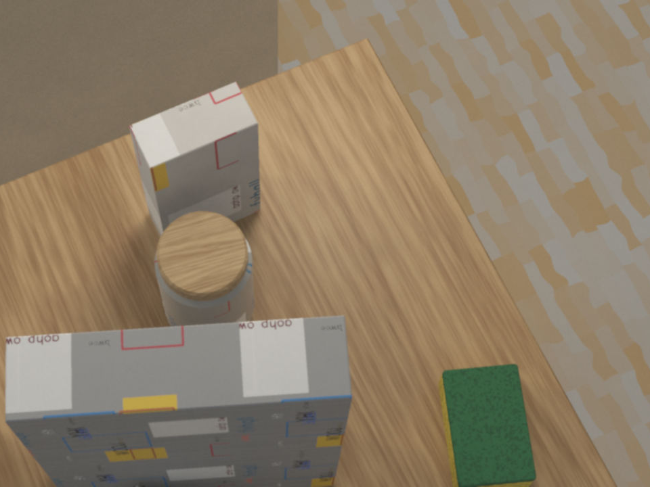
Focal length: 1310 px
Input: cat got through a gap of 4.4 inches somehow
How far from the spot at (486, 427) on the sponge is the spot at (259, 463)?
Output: Roughly 7.6 inches.
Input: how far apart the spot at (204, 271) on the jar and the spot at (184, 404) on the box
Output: Roughly 7.9 inches.
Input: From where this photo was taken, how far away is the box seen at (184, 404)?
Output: Roughly 30.4 inches.
